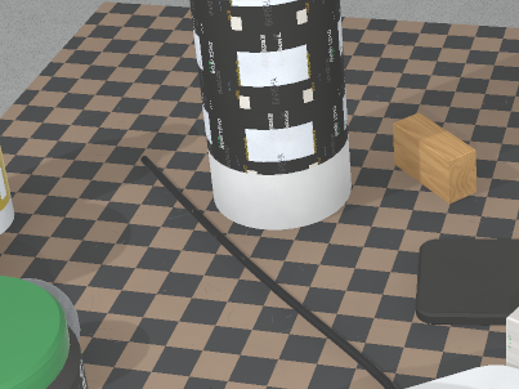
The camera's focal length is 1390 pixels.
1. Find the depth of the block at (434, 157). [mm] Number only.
863
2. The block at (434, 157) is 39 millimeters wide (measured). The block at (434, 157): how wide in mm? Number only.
39
